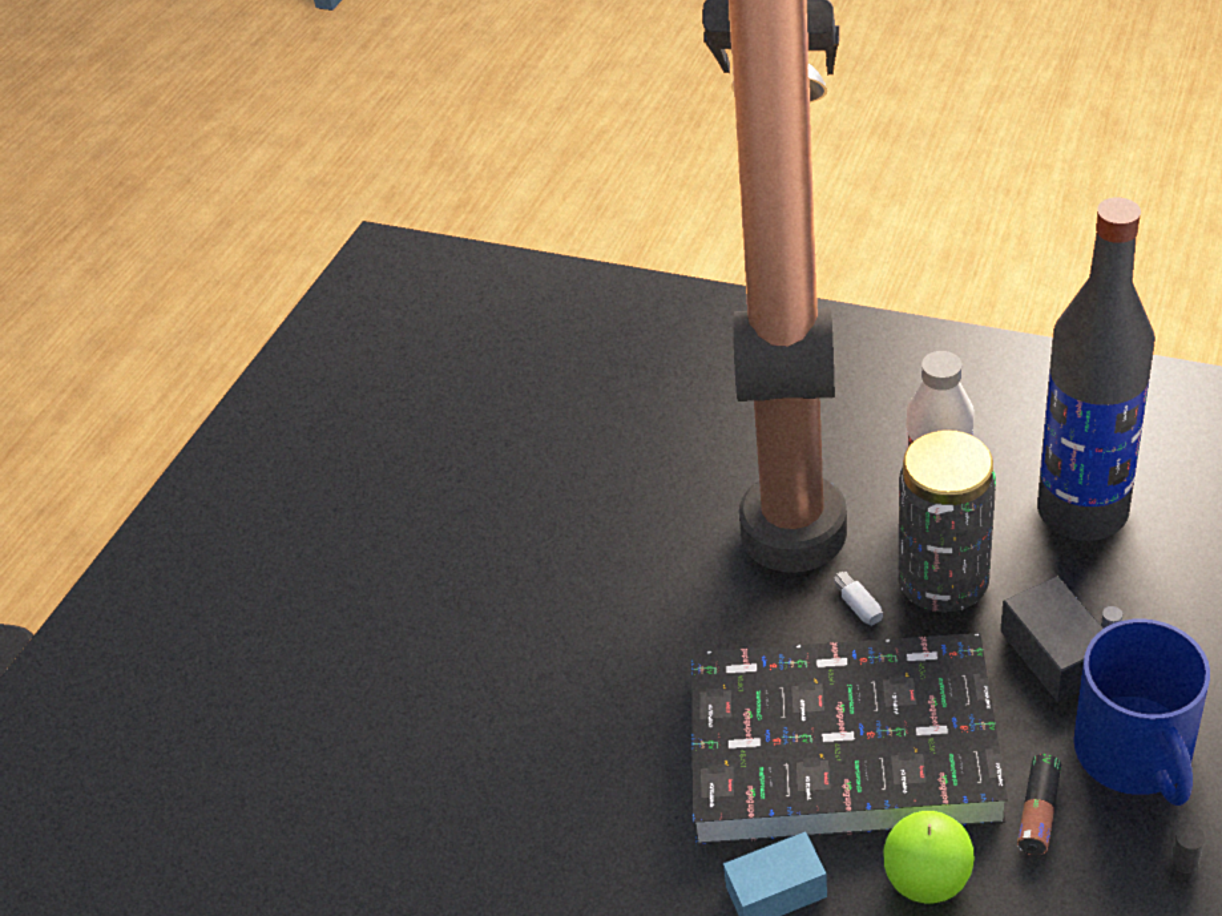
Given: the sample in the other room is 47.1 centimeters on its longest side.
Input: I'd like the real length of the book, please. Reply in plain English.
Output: The span of the book along its longest direction is 21.3 centimeters.
